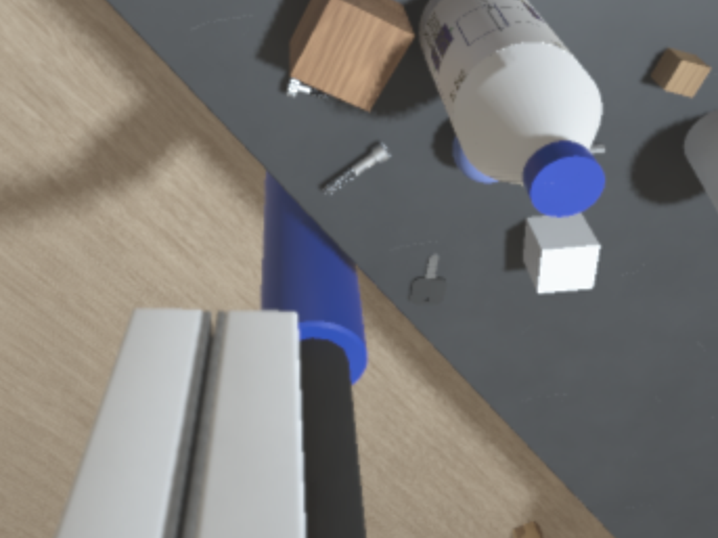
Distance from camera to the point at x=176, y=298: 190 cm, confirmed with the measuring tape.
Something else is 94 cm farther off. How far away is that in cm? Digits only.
284

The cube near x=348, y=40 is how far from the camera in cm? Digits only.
43.9

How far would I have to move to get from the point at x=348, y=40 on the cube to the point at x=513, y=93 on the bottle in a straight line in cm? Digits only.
12.5

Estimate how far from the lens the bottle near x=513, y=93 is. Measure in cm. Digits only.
36.3

